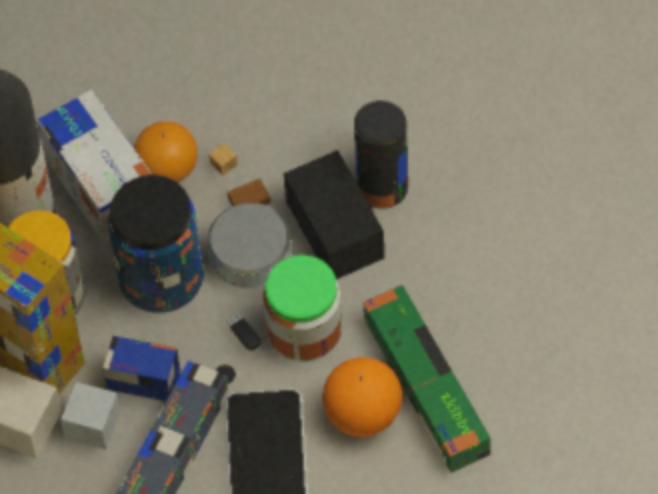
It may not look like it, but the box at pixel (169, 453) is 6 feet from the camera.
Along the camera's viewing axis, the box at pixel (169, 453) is 6 feet out.
